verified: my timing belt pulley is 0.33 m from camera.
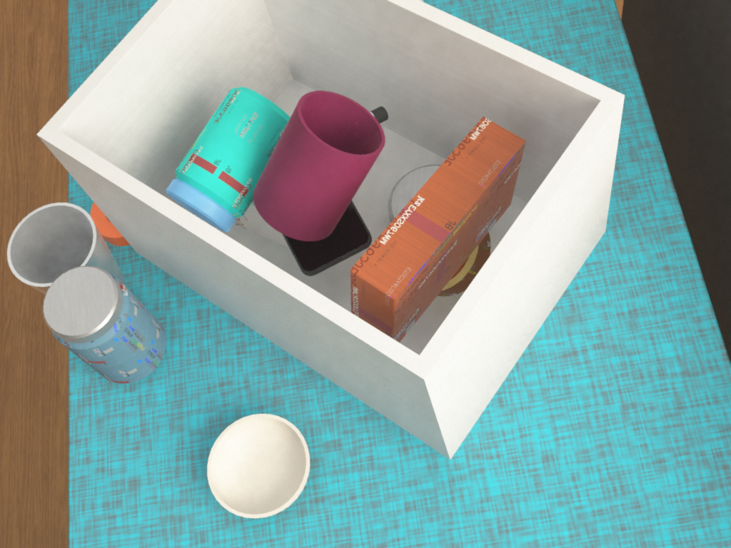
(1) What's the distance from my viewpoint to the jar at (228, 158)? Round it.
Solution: Roughly 0.82 m.
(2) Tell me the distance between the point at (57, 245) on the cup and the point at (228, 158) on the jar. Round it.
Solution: Roughly 0.23 m.
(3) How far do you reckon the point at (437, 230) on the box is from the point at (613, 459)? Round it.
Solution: Roughly 0.26 m.
